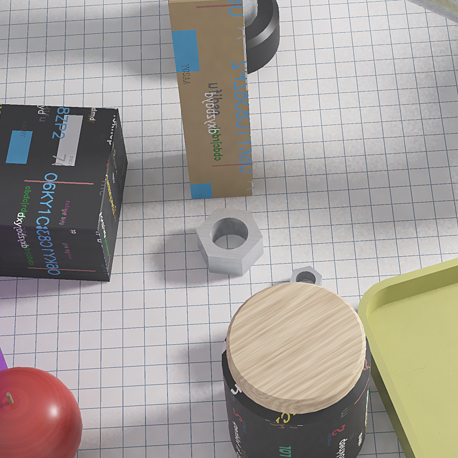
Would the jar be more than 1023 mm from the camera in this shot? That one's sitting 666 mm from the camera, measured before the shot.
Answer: No.
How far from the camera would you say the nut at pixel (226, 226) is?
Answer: Approximately 815 mm.
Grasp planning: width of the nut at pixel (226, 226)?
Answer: Approximately 36 mm.
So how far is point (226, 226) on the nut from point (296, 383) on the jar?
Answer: Approximately 169 mm.
